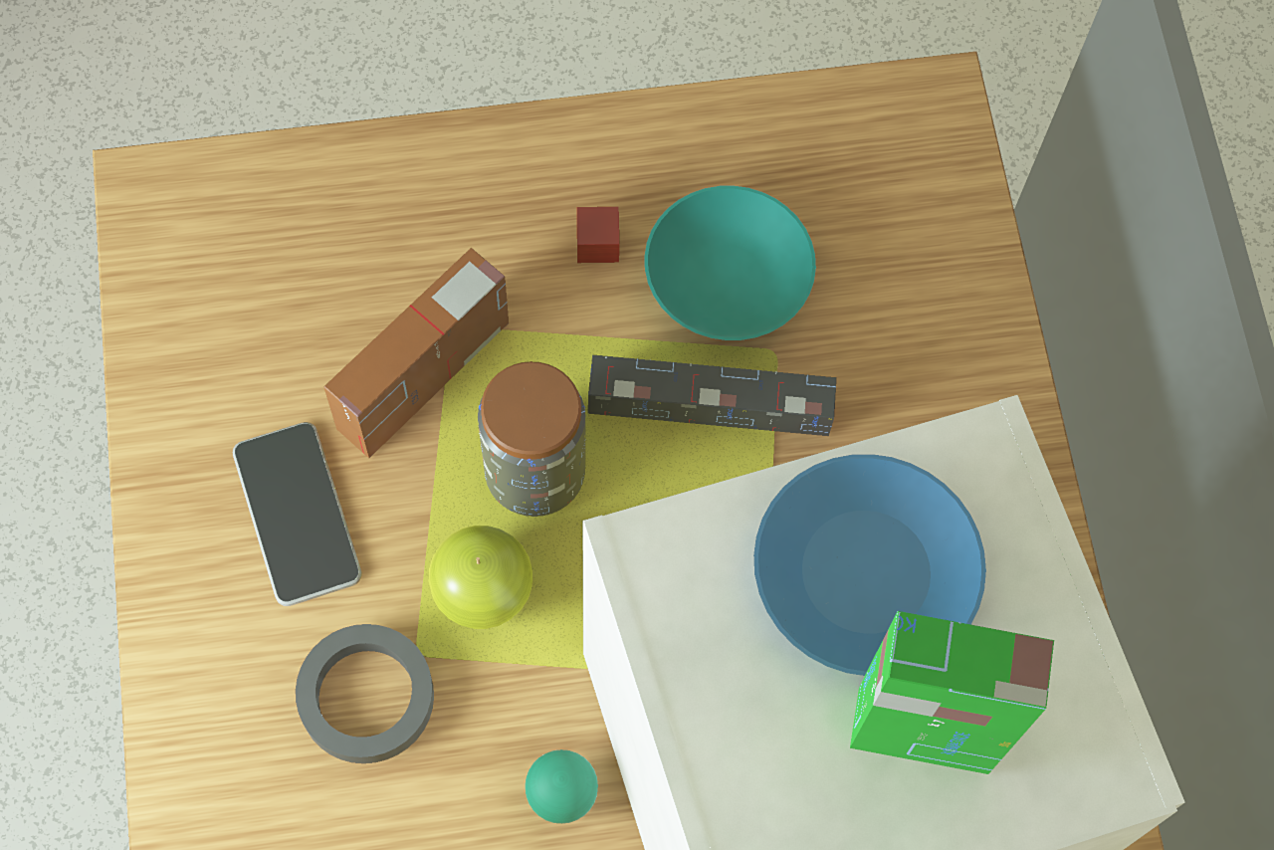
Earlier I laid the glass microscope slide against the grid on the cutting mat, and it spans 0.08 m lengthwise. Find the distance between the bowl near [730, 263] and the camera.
about 1.79 m
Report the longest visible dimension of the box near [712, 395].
about 0.2 m
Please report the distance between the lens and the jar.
about 1.57 m
